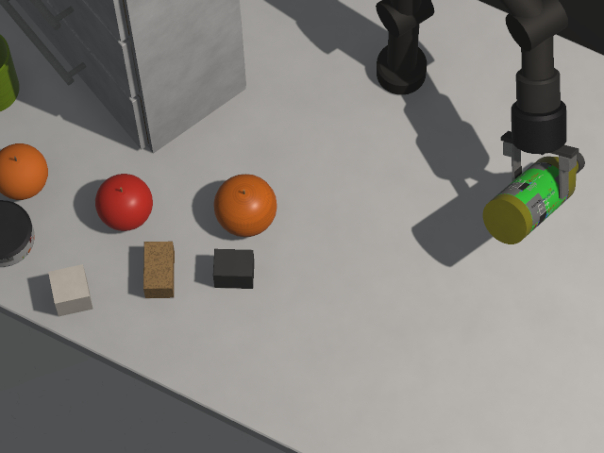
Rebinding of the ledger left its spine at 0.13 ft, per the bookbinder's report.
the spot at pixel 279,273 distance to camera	9.5 ft
